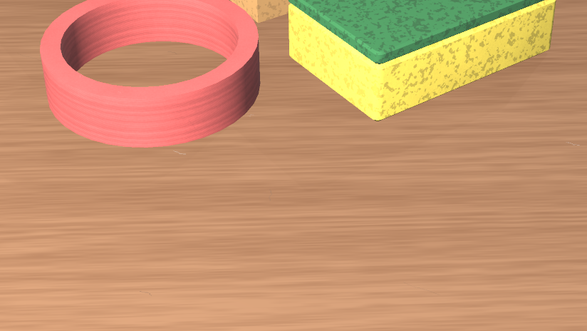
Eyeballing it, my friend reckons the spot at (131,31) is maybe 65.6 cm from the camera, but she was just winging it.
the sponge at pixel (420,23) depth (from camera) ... 52.5 cm
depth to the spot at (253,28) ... 54.5 cm
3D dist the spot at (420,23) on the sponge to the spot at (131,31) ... 13.9 cm
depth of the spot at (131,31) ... 57.7 cm
